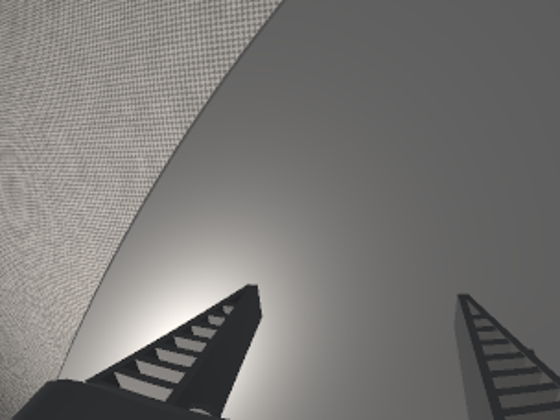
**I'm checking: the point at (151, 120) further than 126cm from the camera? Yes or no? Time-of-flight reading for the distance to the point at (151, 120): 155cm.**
Yes

